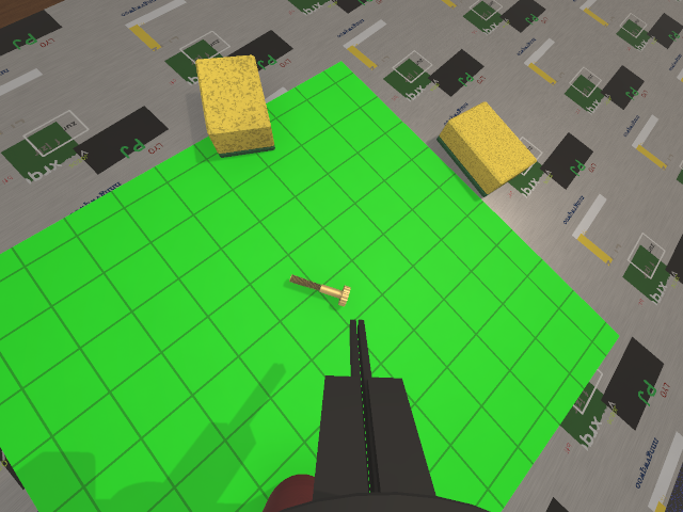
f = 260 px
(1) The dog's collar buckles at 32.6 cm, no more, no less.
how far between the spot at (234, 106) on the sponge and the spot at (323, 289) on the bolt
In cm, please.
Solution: 19.7
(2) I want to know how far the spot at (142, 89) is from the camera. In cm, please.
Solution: 29.2
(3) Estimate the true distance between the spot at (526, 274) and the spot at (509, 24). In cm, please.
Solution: 38.9
